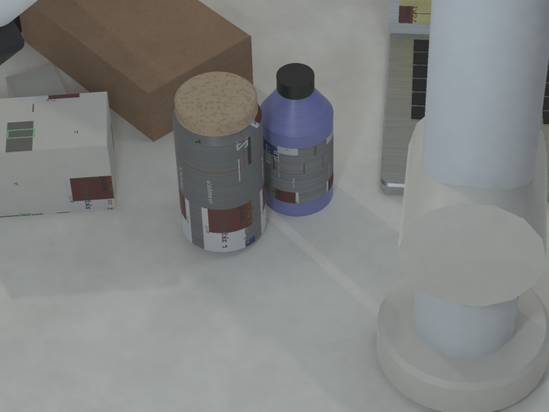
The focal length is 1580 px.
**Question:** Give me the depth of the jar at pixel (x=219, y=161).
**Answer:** 120 cm

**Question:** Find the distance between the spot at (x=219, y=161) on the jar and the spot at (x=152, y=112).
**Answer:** 17 cm

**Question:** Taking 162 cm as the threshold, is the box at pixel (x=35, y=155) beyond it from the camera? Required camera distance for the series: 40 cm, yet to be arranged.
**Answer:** nope

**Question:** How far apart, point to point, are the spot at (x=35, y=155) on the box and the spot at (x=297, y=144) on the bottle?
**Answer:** 21 cm

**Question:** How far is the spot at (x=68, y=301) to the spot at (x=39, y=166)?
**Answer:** 12 cm

